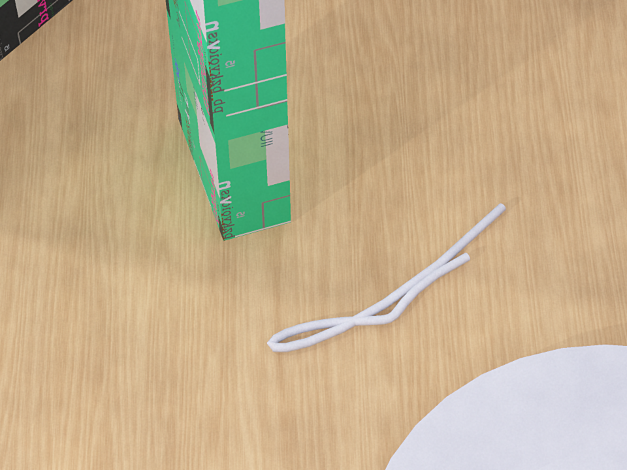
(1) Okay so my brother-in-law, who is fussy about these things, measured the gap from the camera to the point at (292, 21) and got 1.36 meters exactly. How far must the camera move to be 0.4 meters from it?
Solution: 0.96 meters
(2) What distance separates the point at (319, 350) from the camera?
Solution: Approximately 1.2 meters
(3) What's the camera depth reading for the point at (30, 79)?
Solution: Approximately 1.33 meters
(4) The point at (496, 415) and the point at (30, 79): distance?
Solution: Approximately 0.428 meters
